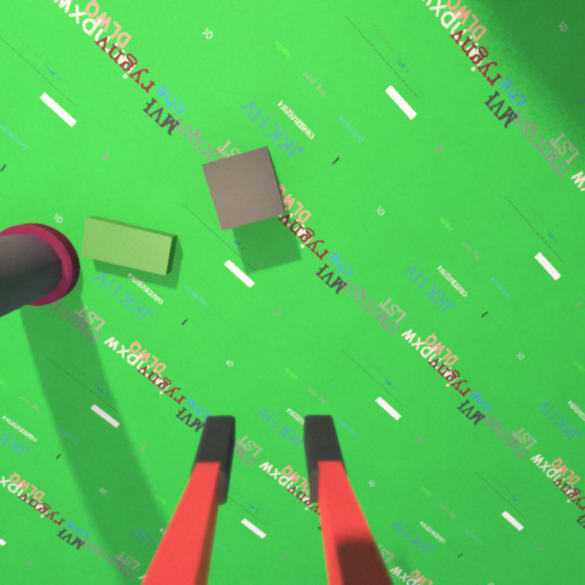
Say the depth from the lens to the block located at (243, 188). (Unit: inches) 15.1
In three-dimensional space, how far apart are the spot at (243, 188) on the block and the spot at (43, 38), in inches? 10
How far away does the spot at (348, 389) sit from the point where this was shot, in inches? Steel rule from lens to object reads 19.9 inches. 19.9
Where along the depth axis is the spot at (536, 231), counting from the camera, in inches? 18.1
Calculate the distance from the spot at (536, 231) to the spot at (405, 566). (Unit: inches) 18.9
